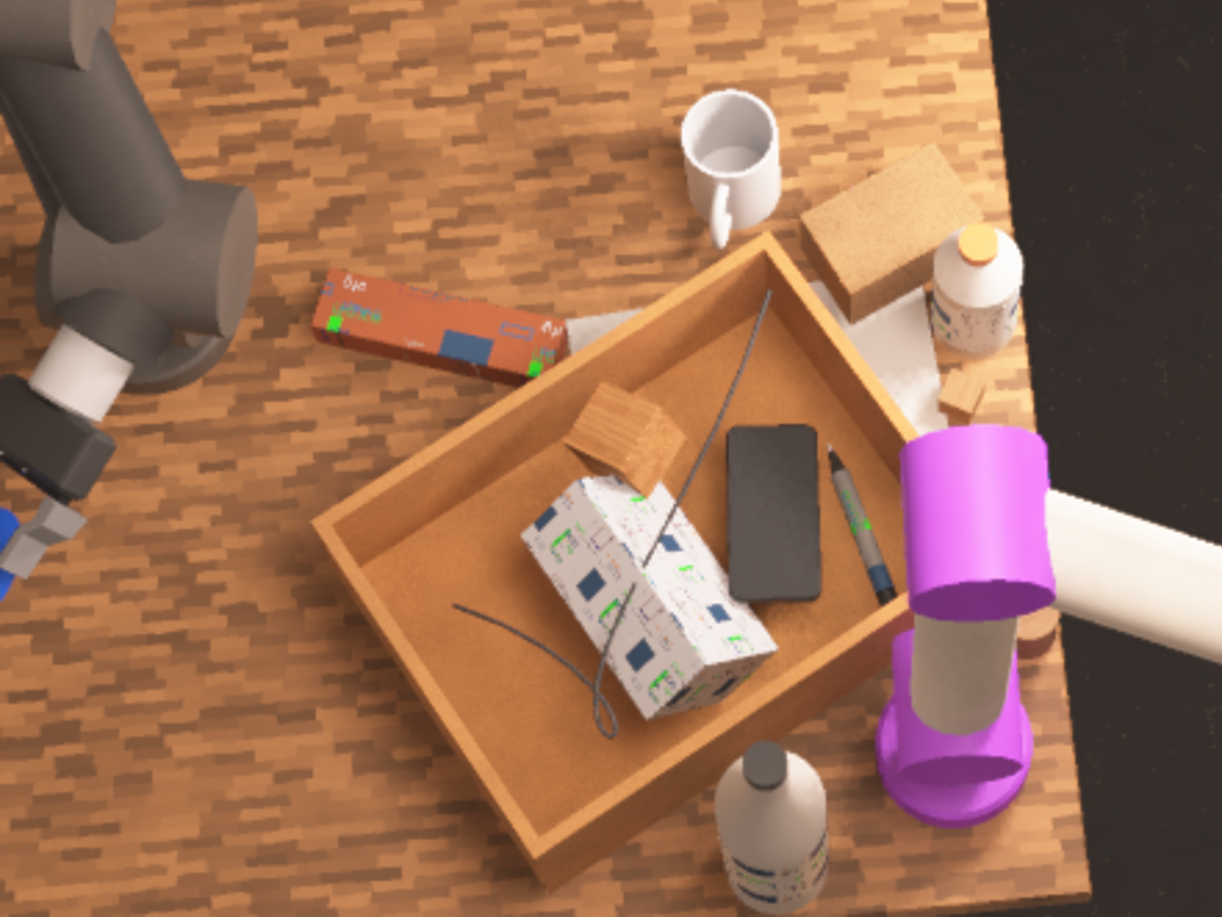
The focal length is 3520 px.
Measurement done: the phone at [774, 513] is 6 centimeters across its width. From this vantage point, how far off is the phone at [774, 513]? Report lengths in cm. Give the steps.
True span ≈ 6.0 cm (as stated)
Edges: (730, 515), (818, 512)
Apparent span = √((818 − 730)² + (515 − 512)²) = 88 px
Distance = focal length × true span / apparent span = 3520 × 6.0 / 88 = 240.0 cm
